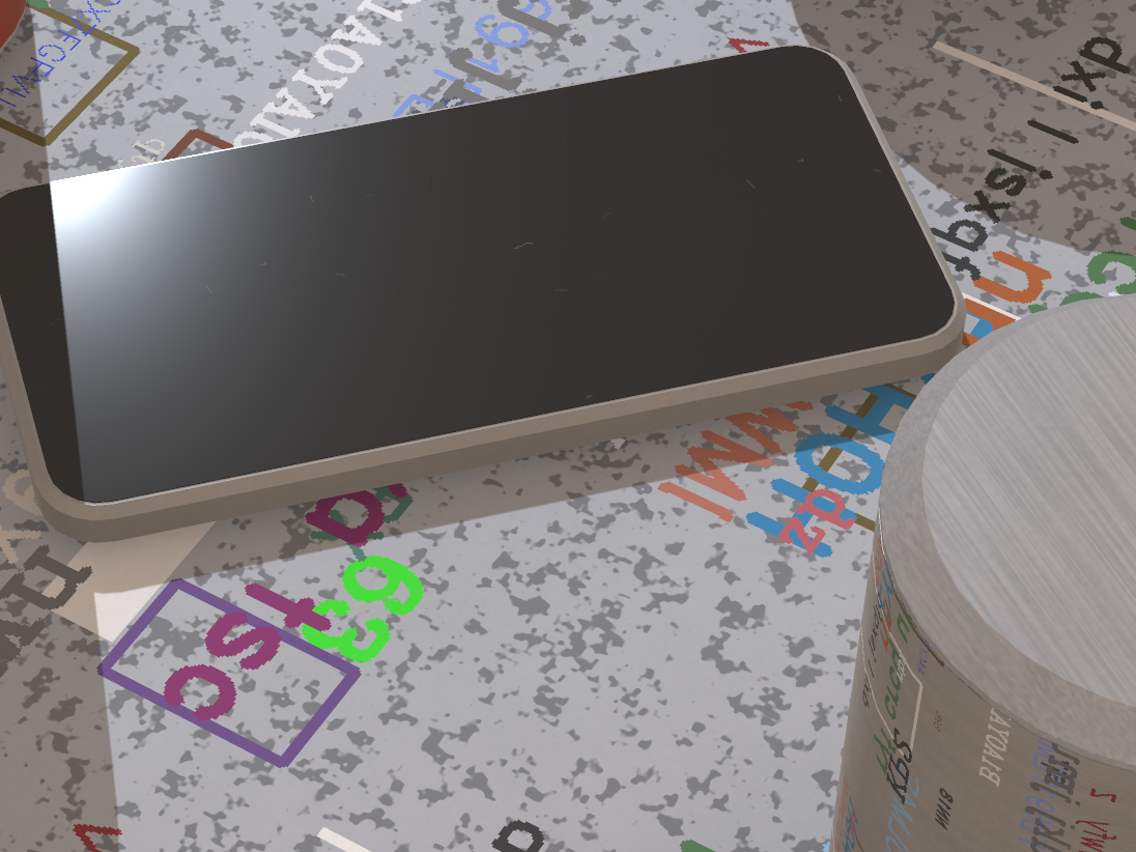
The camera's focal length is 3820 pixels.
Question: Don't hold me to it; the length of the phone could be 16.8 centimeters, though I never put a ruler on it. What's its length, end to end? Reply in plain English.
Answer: Along its longest axis, the phone measures 14.1 centimeters.

